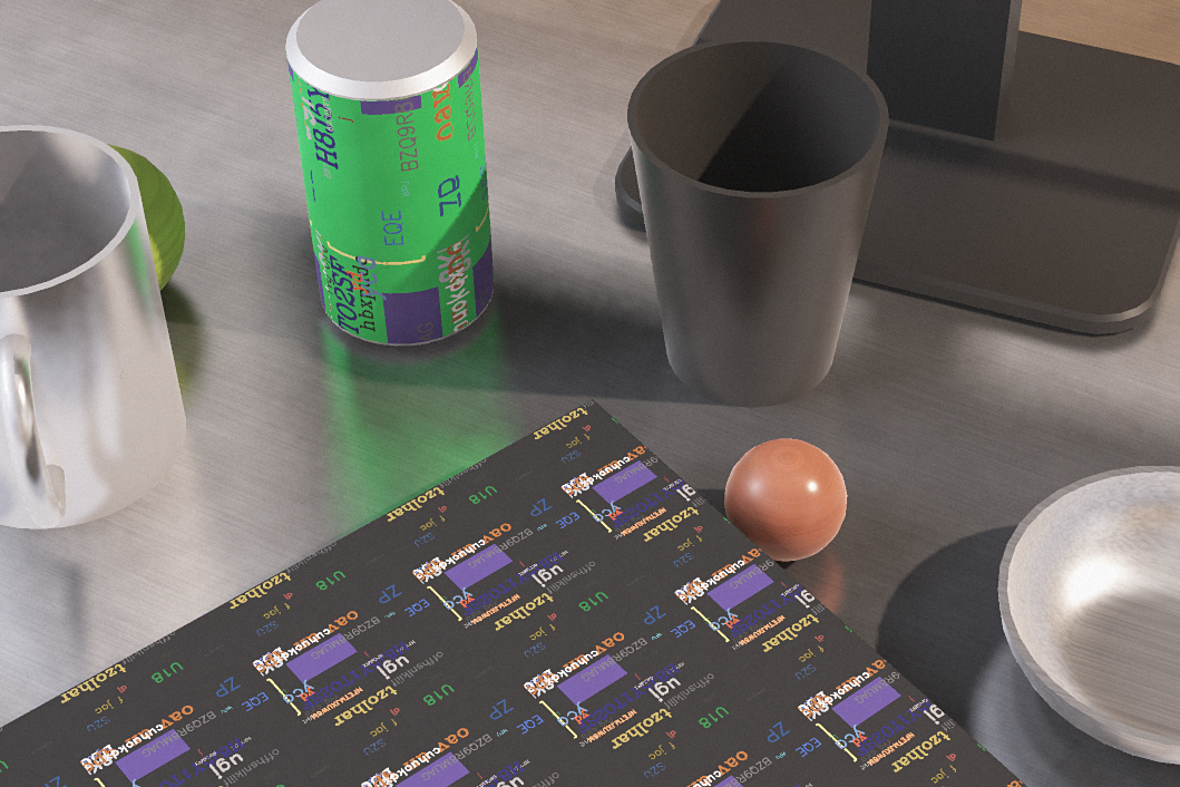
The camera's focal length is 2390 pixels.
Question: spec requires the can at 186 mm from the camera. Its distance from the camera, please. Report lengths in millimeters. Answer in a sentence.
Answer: The range from the camera to the can is 827 mm.

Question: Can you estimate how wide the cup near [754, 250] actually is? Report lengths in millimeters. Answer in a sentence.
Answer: The width of the cup near [754, 250] is 78 mm.

